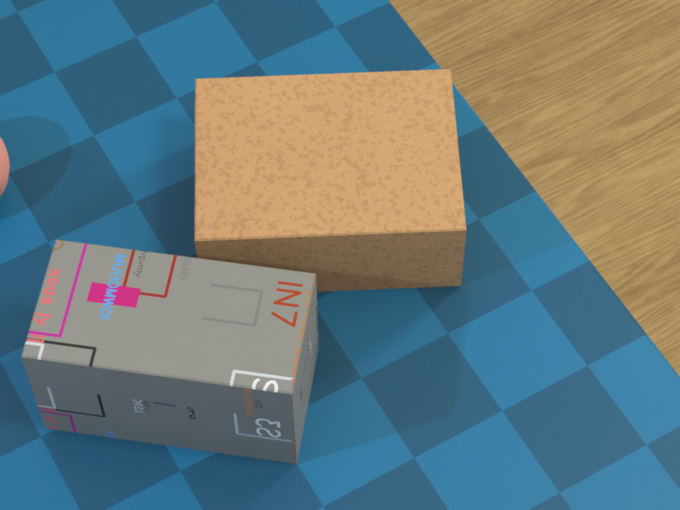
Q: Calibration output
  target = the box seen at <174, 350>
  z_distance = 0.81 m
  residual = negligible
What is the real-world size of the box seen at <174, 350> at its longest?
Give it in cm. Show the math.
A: Depth ≈ 81.0 cm (from the question)
Endpoints: (29, 329), (314, 369)
Size in the image = √((314 − 29)² + (369 − 329)²) = 288 px
Focal length ≈ 1710 px
Real size = depth × size in the image / focal length = 81.0 × 288 / 1710 = 13.6 cm
